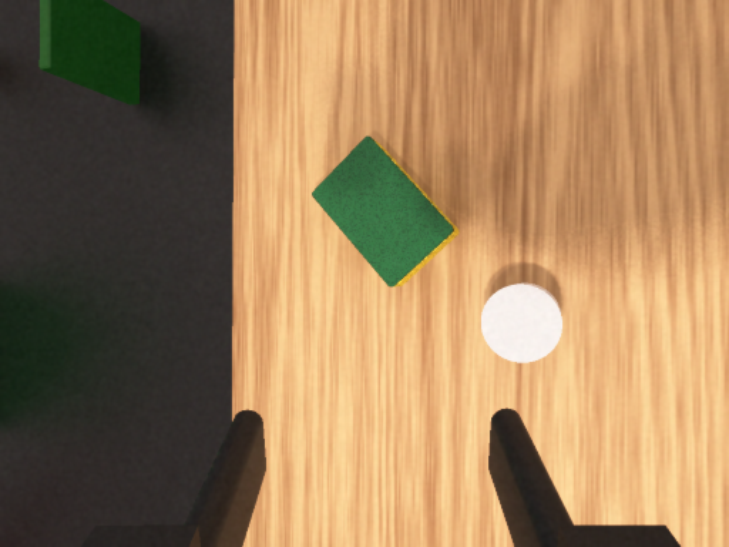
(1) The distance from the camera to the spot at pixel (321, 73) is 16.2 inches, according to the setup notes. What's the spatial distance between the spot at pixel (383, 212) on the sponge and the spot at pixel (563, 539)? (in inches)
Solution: It comes to 12 inches.
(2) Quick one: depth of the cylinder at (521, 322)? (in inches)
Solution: It's 12.4 inches away.
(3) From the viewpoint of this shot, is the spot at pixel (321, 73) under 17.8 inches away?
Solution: Yes.
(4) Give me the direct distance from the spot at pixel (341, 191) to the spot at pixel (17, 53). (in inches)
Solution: 59.8 inches
